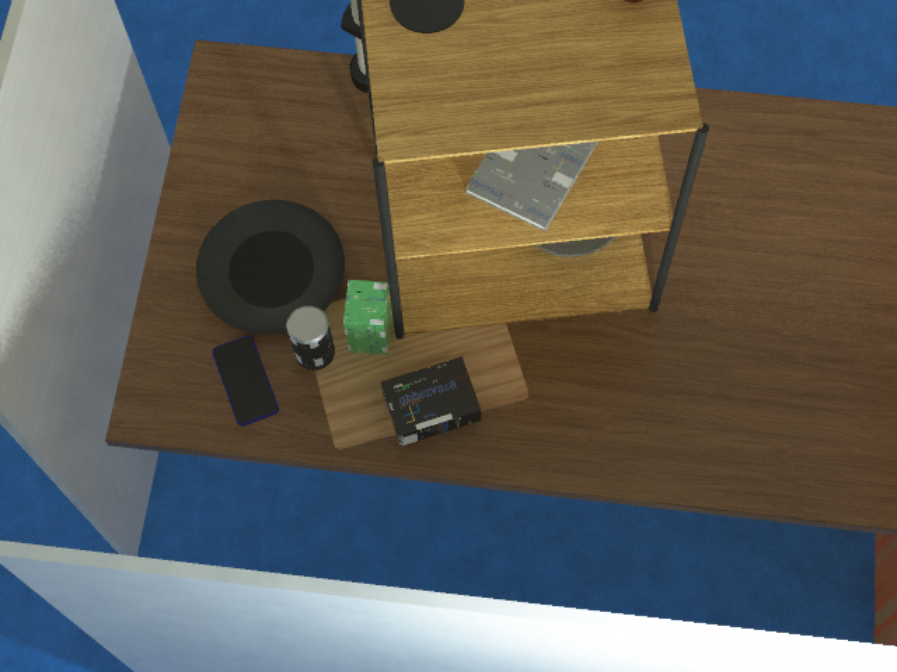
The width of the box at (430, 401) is 14 cm.
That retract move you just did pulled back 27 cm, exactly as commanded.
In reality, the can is 6 cm wide.
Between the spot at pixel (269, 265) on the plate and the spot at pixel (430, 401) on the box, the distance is 38 cm.
